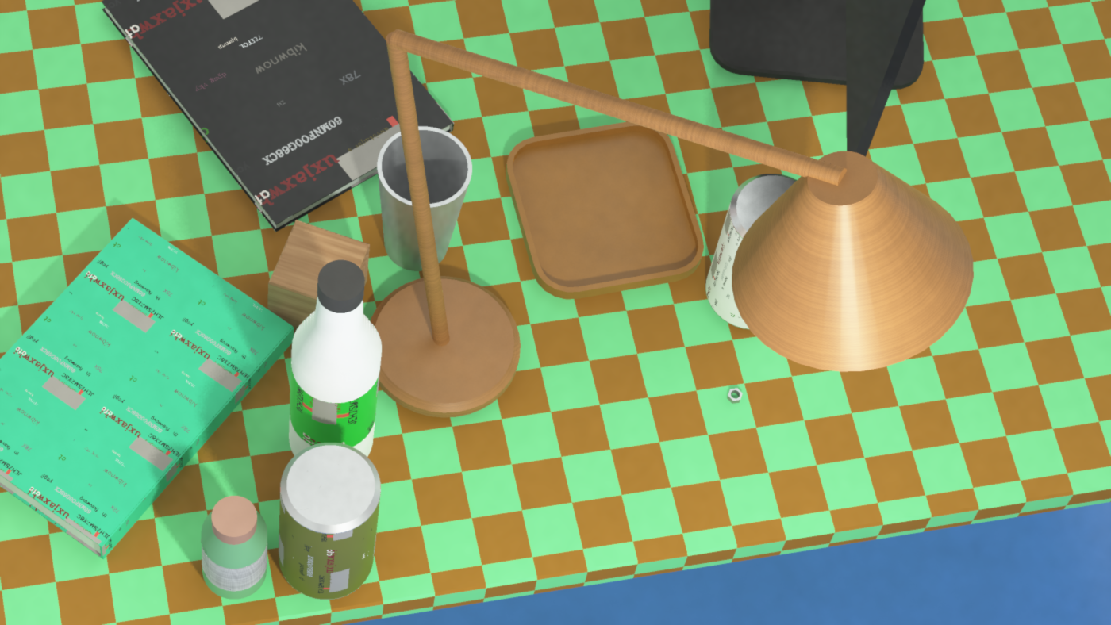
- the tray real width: 13 centimetres
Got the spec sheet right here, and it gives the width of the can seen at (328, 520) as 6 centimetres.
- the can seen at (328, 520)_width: 6 centimetres
